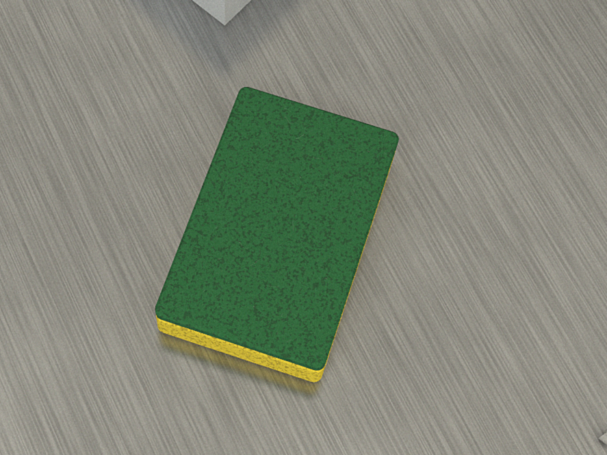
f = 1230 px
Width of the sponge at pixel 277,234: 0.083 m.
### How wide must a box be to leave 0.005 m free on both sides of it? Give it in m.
That would be 0.093 m.

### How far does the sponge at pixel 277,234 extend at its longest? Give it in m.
0.131 m end to end.

